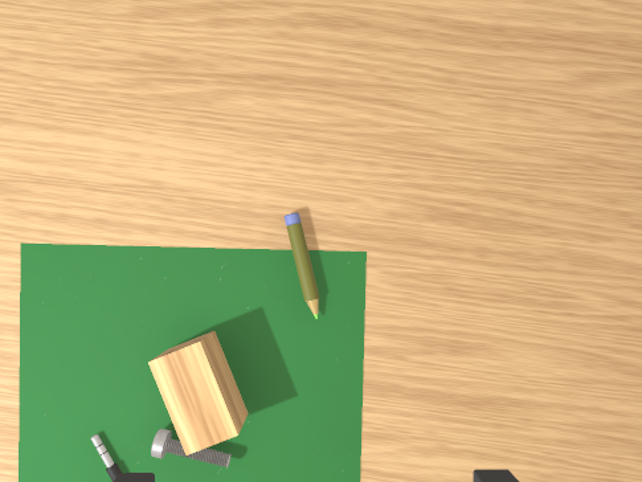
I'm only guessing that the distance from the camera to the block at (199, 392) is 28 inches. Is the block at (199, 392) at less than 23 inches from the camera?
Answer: Yep.
